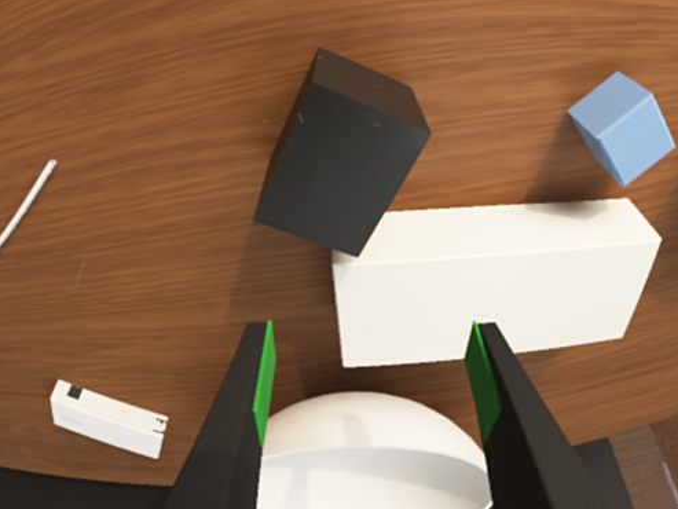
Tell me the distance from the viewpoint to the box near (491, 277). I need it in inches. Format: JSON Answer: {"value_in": 8.2}
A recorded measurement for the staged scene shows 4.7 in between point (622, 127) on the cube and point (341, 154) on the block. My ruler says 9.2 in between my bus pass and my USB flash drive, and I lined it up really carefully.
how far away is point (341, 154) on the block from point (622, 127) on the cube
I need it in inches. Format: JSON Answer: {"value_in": 4.7}
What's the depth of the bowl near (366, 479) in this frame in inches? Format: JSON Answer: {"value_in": 15}
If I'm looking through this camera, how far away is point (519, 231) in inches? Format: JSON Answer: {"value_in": 8.4}
